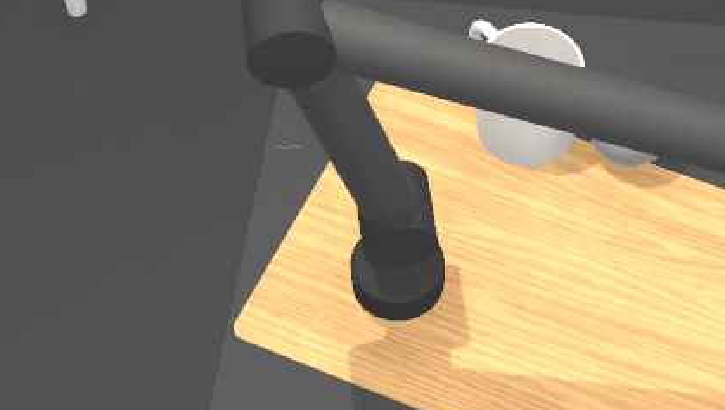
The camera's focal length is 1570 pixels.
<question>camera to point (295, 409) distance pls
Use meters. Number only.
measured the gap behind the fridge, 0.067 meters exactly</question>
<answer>1.138</answer>
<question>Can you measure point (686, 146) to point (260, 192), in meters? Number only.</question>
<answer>0.421</answer>
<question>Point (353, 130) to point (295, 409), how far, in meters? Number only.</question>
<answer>0.243</answer>
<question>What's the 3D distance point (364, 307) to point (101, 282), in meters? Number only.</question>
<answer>0.972</answer>
